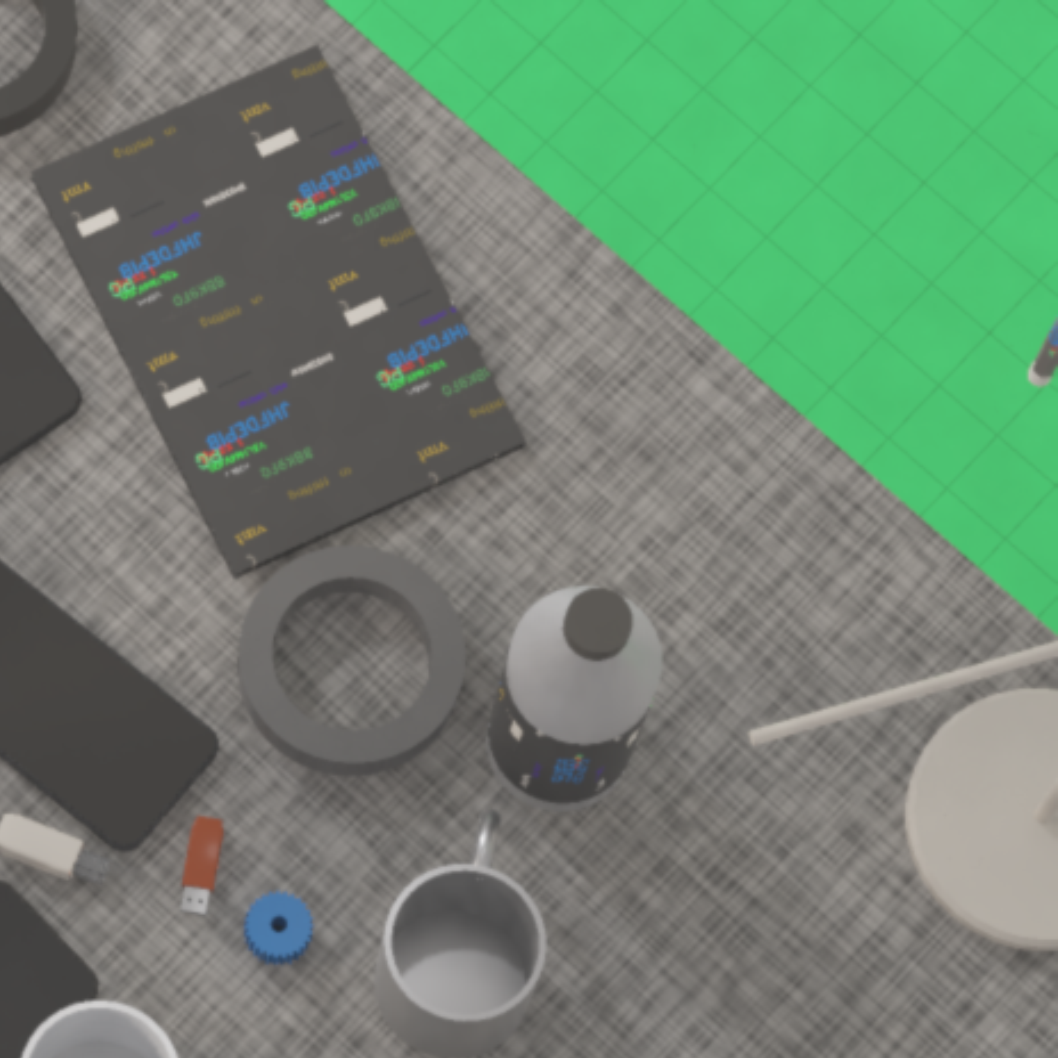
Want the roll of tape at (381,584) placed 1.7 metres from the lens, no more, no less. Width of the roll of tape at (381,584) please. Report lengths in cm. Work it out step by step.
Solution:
Depth ≈ 258.9 cm
Opposite edges: (238, 661), (464, 661)
Span in pixels = 464 - 238 = 226 px
Focal length ≈ 5450 px
True span = depth × span in pixels / focal length = 258.9 × 226 / 5450 = 10.7 cm
